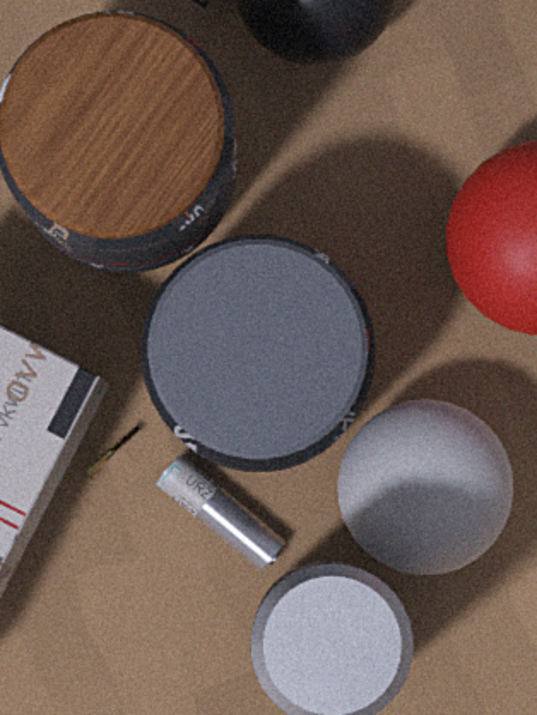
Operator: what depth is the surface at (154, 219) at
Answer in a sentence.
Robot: The z-distance from the camera to the surface at (154, 219) is 113.5 cm.
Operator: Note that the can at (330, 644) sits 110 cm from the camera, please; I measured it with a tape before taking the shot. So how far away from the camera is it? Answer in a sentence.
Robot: The can at (330, 644) has a depth from the camera of 110 cm.
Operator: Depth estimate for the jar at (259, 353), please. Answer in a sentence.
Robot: The jar at (259, 353) sits 114.2 cm from the camera.
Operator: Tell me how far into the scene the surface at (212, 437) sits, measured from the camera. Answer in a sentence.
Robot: The distance between the lens and the surface at (212, 437) is 114.1 cm.
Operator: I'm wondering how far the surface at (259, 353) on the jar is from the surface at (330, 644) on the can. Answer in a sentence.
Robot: As the crow flies, the surface at (330, 644) on the can to the surface at (259, 353) on the jar is 10.5 cm.
